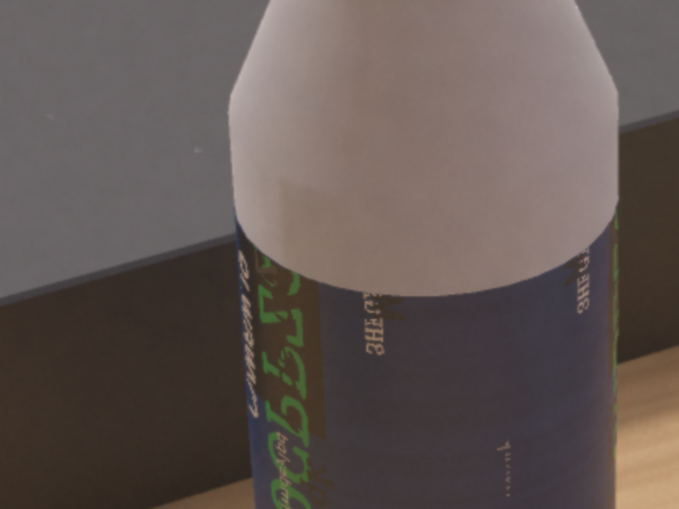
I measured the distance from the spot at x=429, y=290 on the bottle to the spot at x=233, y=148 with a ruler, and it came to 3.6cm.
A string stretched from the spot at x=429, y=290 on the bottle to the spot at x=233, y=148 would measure 3.6cm.
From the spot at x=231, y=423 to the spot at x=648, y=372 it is 8.1cm.
